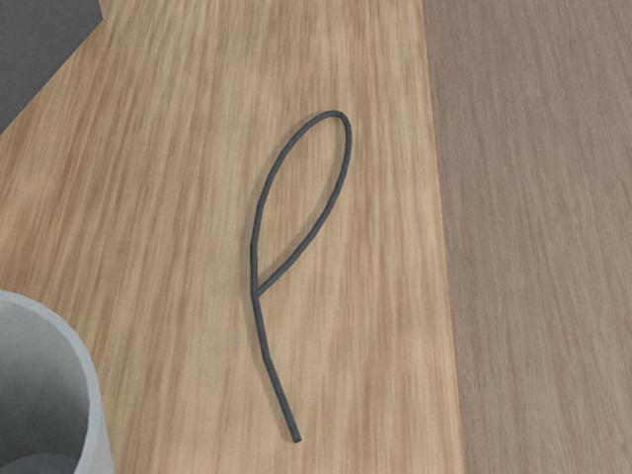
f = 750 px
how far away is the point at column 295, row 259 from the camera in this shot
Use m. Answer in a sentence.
In camera coordinates, the point at column 295, row 259 has a depth of 0.359 metres.
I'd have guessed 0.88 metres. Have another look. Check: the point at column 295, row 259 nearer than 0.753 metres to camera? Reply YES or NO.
YES
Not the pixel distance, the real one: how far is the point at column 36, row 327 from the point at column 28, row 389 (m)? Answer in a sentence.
A string stretched from the point at column 36, row 327 to the point at column 28, row 389 would measure 0.045 metres.
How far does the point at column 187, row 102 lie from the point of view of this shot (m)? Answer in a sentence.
The range from the camera to the point at column 187, row 102 is 0.421 metres.
